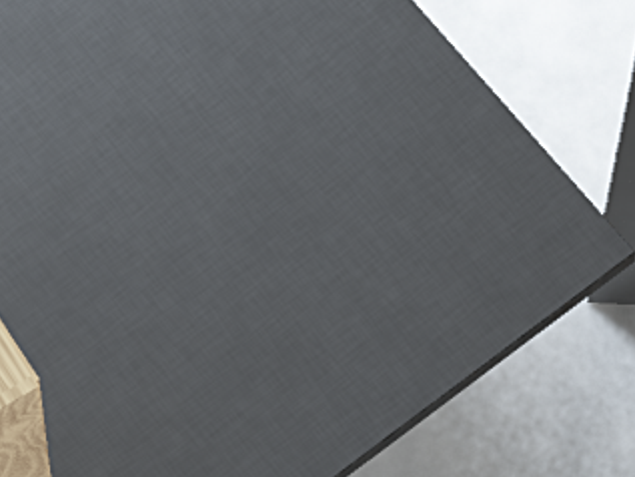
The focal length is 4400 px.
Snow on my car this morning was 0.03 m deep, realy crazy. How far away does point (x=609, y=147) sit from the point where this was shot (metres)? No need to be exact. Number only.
5.4
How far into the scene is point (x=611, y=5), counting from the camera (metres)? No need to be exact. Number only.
5.4
